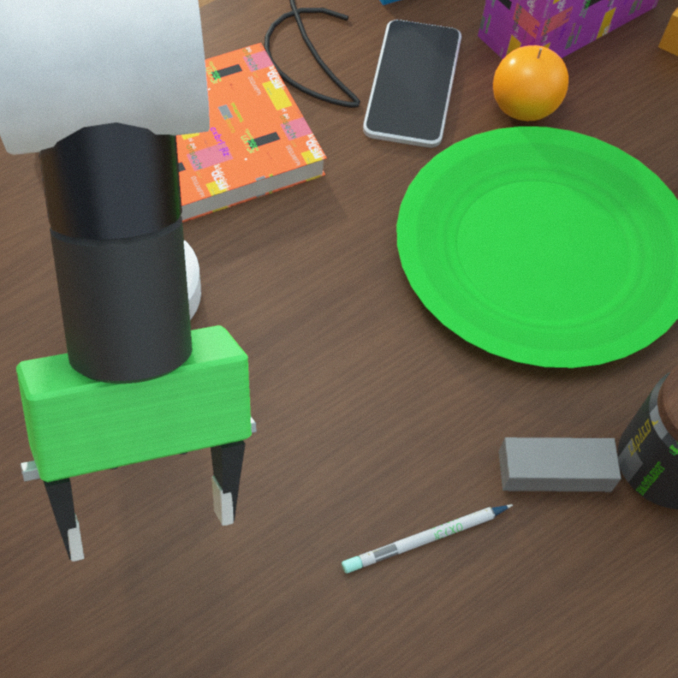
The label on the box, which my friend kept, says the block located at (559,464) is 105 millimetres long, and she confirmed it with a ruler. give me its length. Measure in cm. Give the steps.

Real size = 10.5 cm (from the question)
Answer: 10.5 cm
